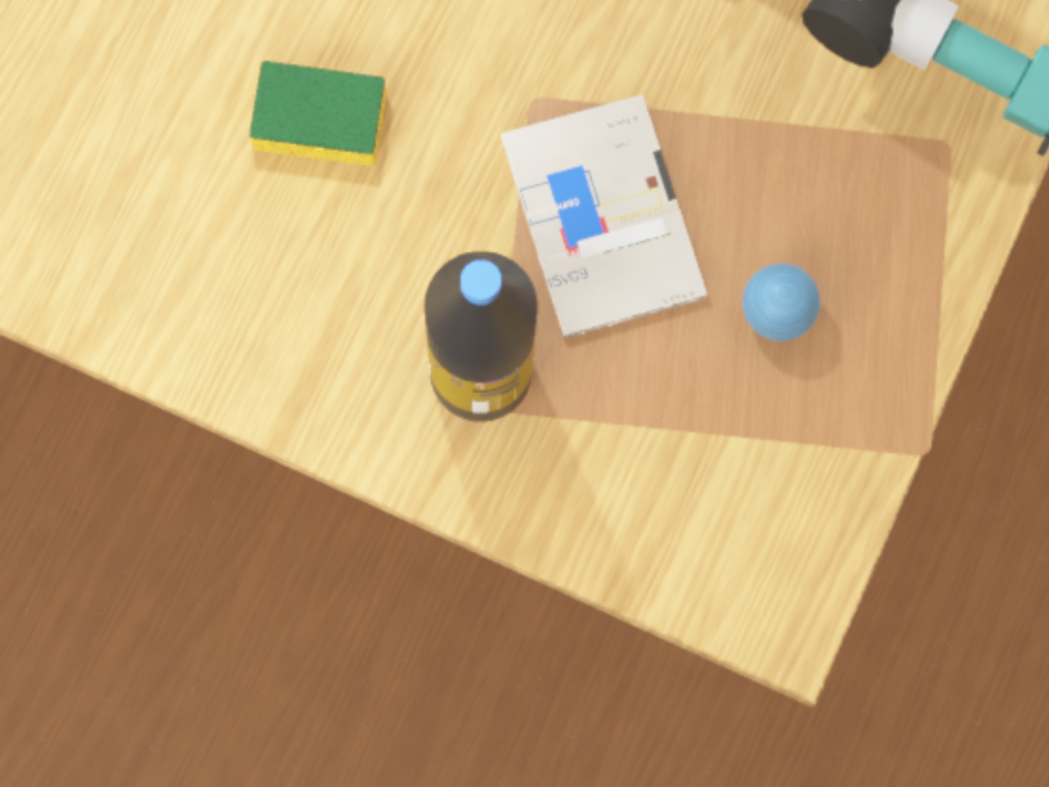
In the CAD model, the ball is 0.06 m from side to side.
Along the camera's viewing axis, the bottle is 1.88 m out.
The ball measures 0.06 m across.
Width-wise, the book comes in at 0.12 m.
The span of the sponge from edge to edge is 0.07 m.
